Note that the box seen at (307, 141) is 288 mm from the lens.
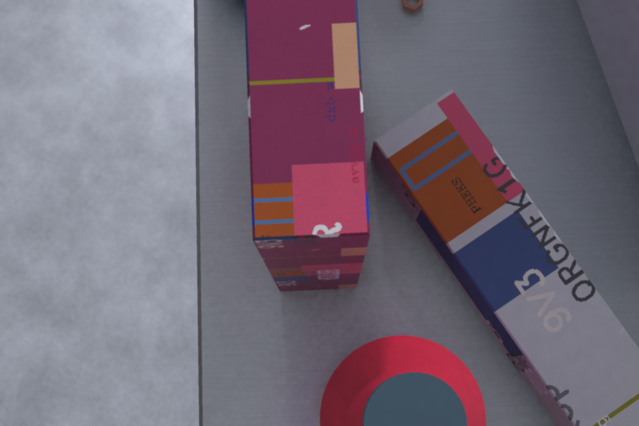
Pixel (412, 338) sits 323 mm from the camera.
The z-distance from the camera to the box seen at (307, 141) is 288 mm.
